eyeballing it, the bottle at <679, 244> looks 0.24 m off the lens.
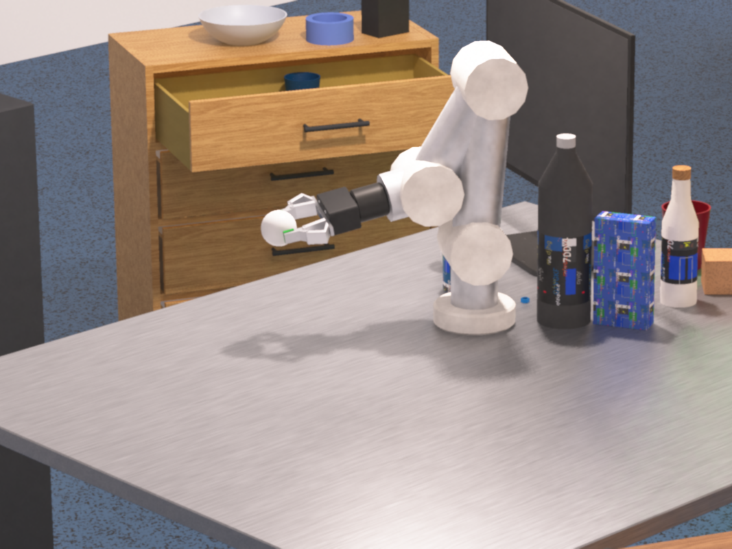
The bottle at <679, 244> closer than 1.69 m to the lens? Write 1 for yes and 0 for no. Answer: 0
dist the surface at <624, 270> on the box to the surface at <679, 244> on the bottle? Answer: 0.14 m.
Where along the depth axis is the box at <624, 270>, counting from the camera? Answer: 4.81 m.
